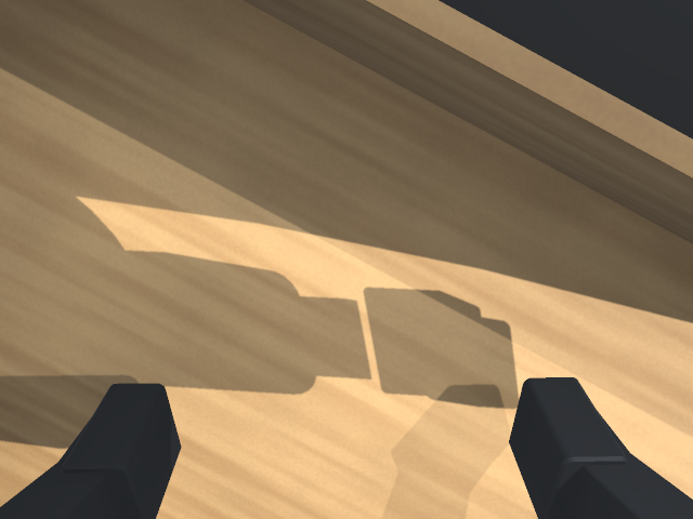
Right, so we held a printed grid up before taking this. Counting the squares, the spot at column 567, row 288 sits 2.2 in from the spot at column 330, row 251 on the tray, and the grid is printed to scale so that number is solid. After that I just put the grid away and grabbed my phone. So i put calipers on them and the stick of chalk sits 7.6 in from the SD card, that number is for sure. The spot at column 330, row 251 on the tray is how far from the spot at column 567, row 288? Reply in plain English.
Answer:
I get 2.2 in.
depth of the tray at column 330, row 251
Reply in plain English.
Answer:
The depth is 4.3 in.
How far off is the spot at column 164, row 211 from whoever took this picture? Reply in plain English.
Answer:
That's 4.4 in.
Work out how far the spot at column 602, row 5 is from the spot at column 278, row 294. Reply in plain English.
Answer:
3.8 in
